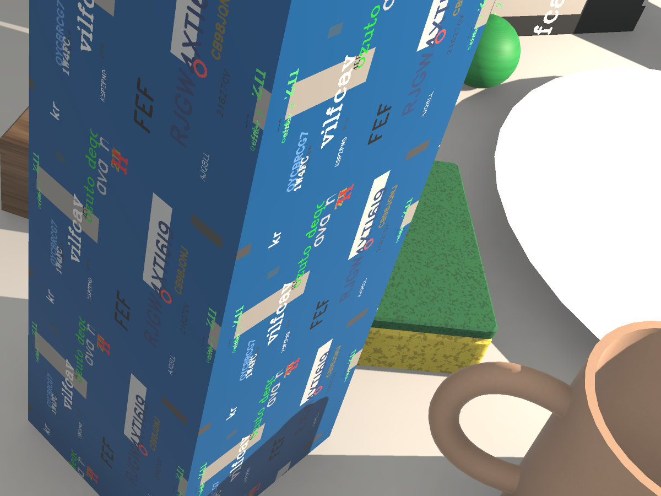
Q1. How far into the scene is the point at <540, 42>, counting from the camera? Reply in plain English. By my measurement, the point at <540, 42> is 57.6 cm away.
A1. It's 57.6 cm.

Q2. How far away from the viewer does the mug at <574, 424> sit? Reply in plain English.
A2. 27.5 cm from the camera.

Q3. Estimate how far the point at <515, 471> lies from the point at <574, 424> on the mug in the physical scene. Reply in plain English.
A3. 4.5 cm

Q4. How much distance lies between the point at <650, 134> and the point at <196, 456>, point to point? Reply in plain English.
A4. Straight line: 35.8 cm.

